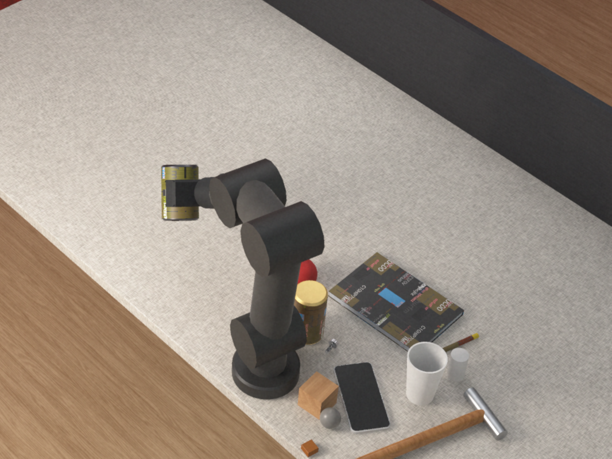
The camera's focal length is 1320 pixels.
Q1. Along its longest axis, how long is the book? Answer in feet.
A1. ~0.7 feet.

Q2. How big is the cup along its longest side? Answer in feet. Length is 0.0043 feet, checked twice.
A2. Roughly 0.4 feet. The 0.0043 feet figure must have the wrong number or unit.

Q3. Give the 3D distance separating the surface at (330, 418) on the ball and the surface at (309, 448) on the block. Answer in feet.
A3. ~0.2 feet.

